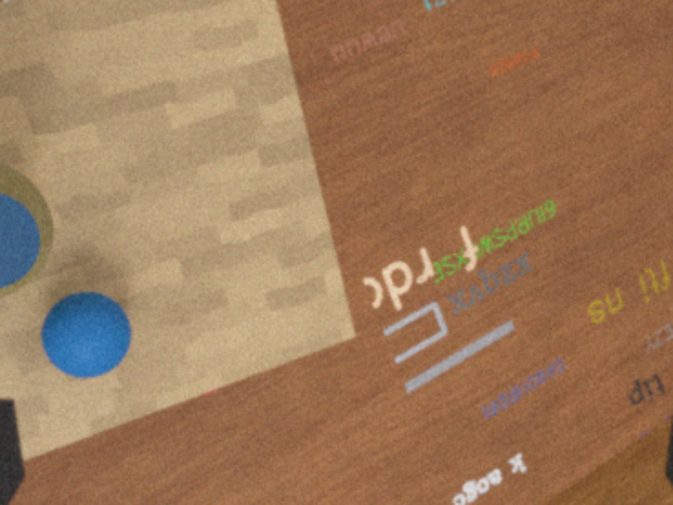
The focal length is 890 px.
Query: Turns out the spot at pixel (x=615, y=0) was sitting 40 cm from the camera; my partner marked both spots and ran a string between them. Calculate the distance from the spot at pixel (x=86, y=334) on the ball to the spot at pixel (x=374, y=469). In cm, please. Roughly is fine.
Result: 14 cm
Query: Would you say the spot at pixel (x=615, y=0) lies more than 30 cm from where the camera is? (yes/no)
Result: yes
